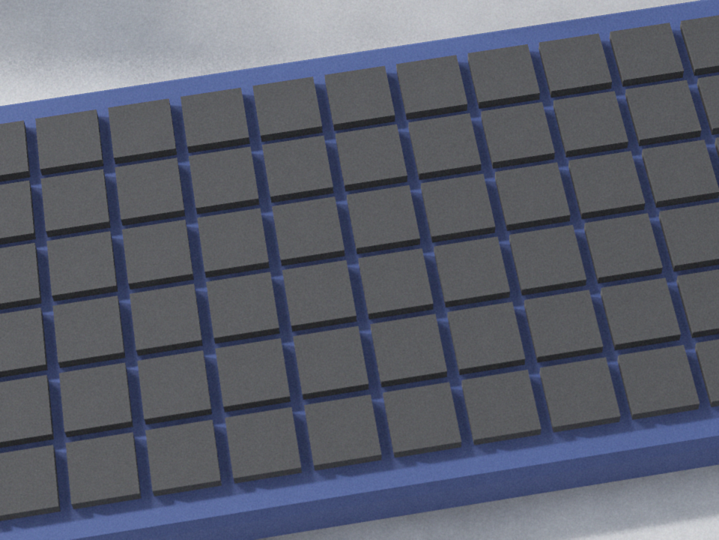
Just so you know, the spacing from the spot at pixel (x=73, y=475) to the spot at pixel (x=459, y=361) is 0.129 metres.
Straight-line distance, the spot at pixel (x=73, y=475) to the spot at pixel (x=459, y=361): 0.129 metres.
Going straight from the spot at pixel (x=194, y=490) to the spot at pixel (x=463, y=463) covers 0.086 metres.
